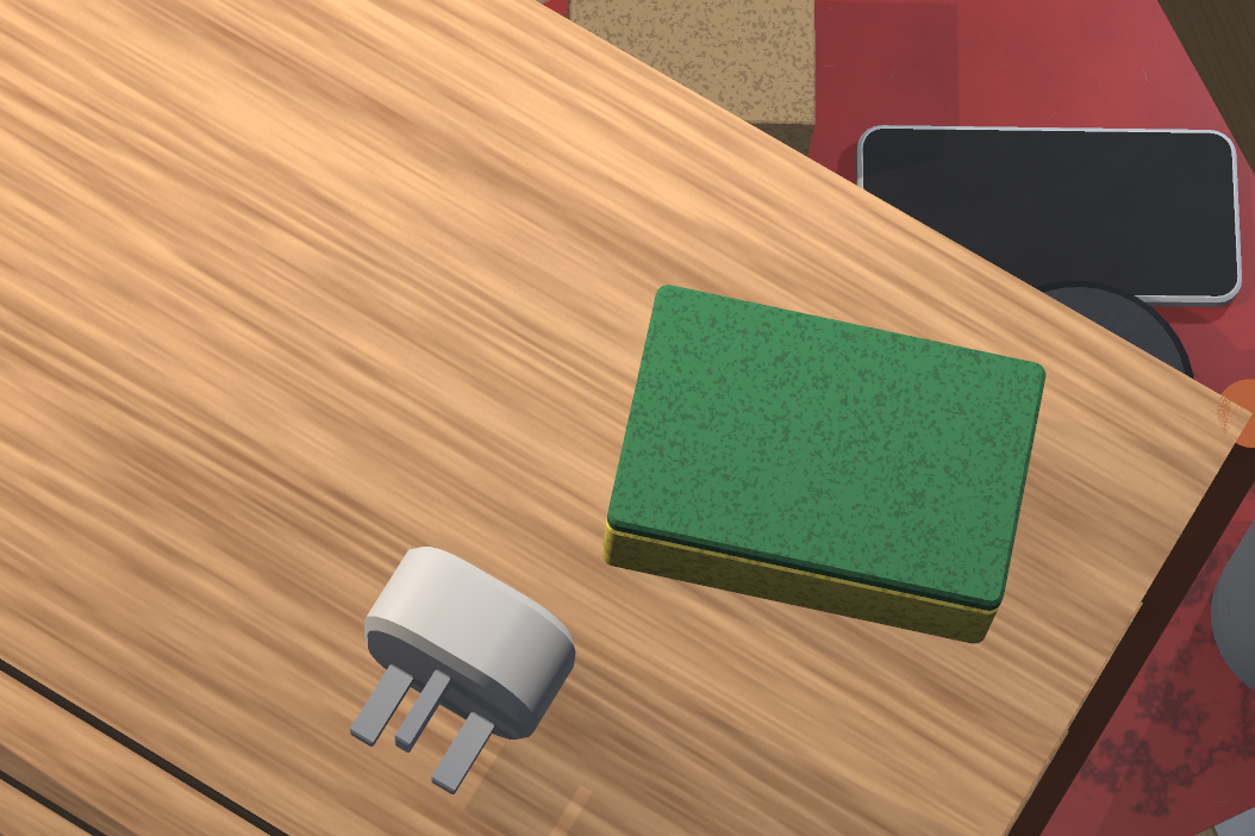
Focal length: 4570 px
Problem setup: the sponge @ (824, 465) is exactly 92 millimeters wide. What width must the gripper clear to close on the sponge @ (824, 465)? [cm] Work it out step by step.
Physical size = 9.2 cm (your figure)
So the width is 9.2 cm.
